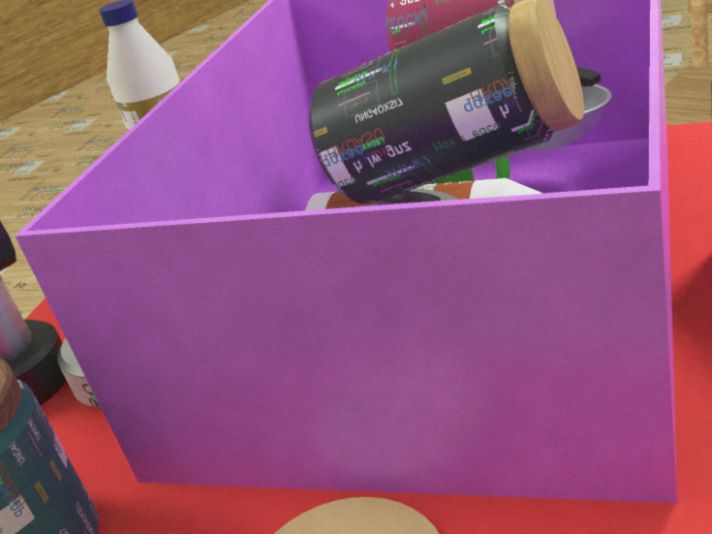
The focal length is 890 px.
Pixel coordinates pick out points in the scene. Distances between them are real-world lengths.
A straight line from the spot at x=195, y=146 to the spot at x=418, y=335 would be 25.9 centimetres long.
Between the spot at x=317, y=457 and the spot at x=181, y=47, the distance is 416.8 centimetres.
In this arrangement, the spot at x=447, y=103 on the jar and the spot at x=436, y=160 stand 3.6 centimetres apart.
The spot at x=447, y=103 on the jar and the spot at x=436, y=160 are 3.6 centimetres apart.
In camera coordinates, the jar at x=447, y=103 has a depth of 47.9 centimetres.
